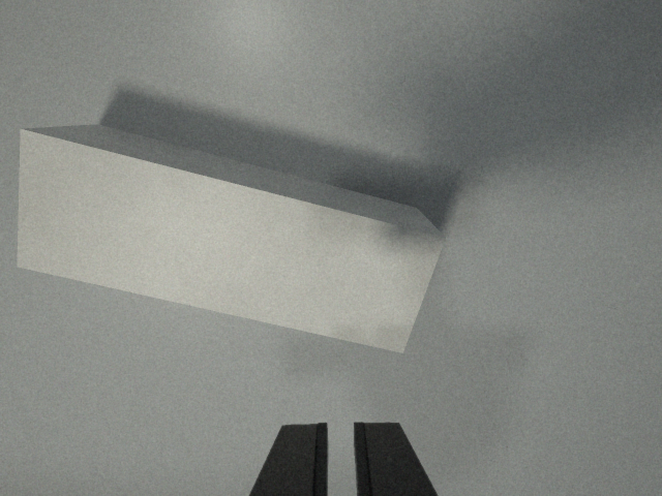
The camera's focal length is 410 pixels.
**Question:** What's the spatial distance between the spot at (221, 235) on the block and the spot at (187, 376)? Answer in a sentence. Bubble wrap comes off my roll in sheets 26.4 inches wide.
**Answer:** Between the spot at (221, 235) on the block and the spot at (187, 376), the distance is 4.3 inches.

